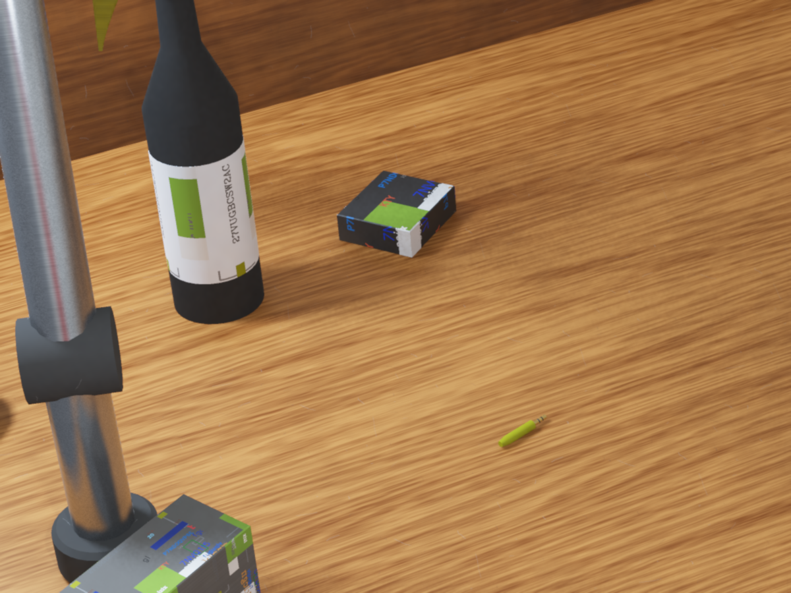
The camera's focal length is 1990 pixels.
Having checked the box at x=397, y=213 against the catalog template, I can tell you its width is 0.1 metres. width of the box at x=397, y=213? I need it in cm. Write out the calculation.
True size = 10.0 cm (your figure)
So the width is 10.0 cm.
